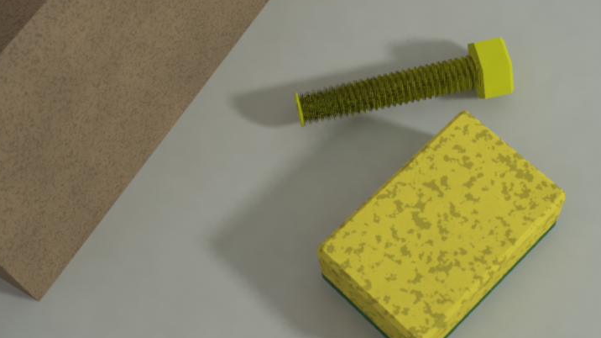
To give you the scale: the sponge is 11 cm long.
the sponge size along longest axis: 11 cm
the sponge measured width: 7.4 cm
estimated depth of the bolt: 54.3 cm
